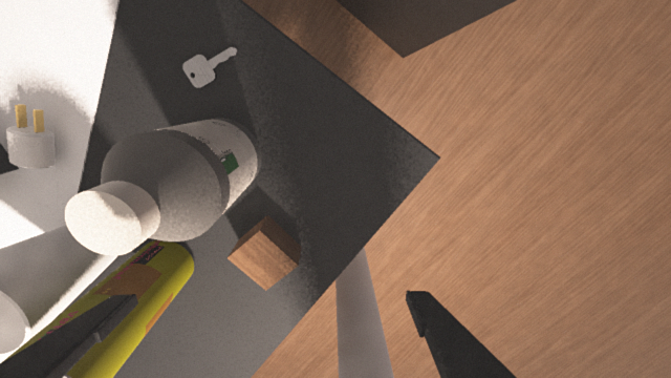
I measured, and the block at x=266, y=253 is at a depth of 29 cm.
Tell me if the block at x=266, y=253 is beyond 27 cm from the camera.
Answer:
Yes.
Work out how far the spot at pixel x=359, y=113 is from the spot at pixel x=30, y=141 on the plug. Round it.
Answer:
33 cm
